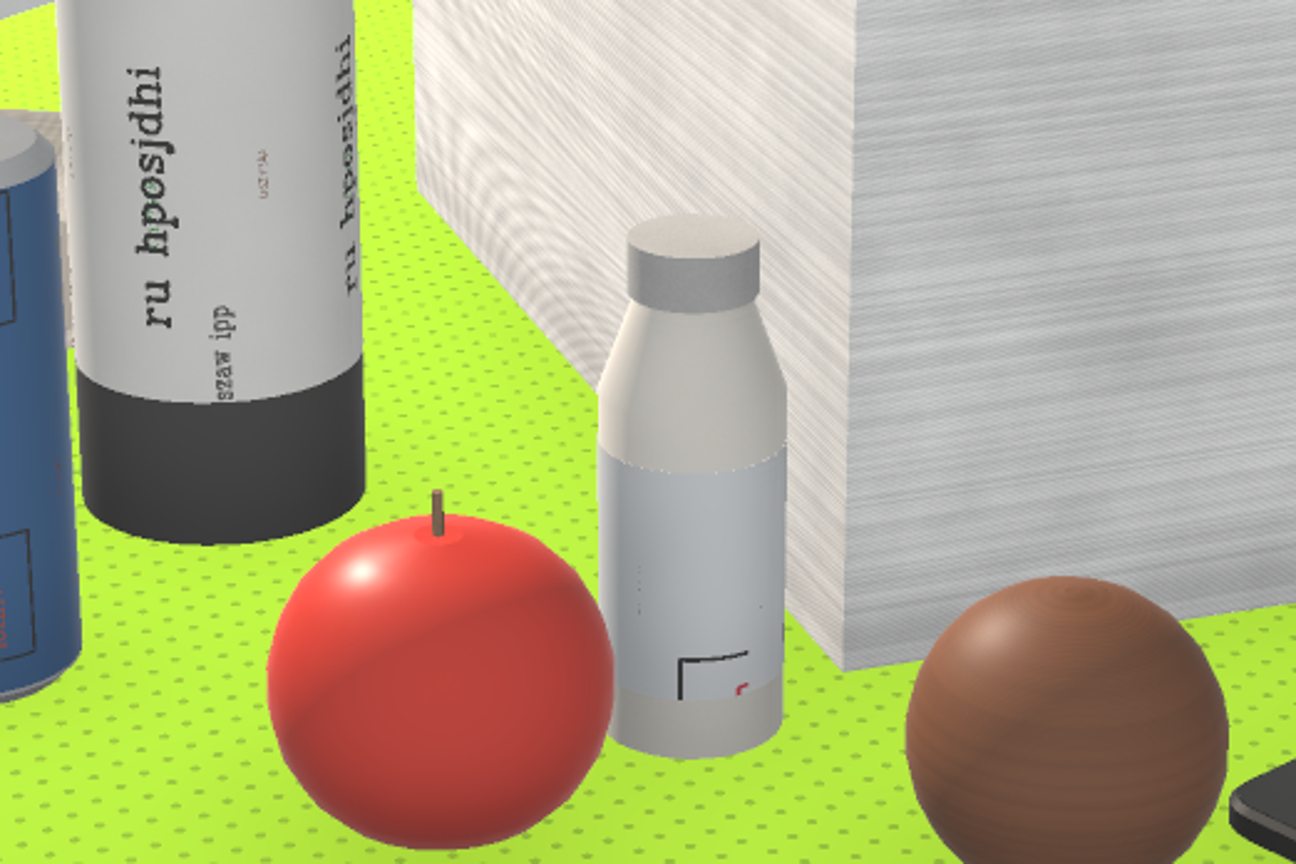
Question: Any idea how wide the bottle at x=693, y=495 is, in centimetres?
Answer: Around 4.2 centimeters

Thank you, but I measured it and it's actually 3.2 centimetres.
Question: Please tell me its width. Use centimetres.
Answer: 3.2 centimeters

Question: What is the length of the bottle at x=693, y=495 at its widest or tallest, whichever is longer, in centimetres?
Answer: Around 9.5 centimeters

